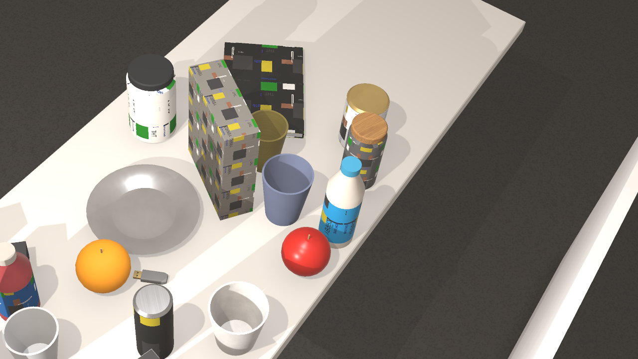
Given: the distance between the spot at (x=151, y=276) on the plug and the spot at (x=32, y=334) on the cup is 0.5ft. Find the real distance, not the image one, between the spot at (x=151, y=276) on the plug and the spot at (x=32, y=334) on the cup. 0.5ft
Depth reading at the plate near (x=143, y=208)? 3.7ft
